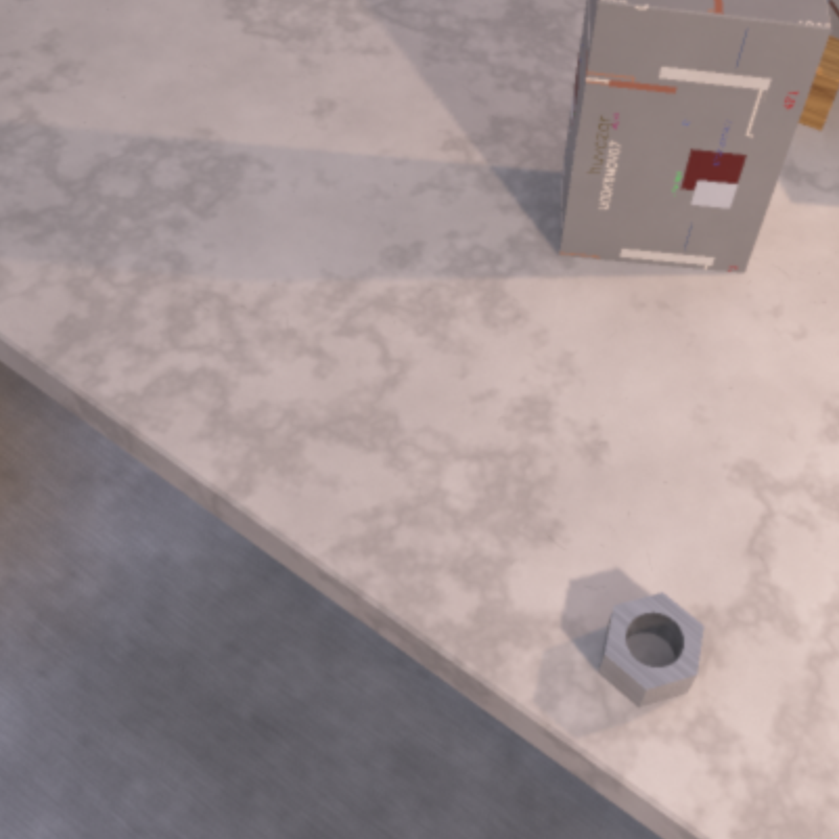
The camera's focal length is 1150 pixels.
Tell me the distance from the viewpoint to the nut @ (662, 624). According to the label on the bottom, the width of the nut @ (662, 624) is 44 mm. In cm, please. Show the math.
Actual size ≈ 4.4 cm, as given
Endpoints: (606, 641), (696, 659)
Size in pixels = √((696 − 606)² + (659 − 641)²) = 92 px
Depth = focal length × actual size / size in pixels = 1150 × 4.4 / 92 = 55.0 cm
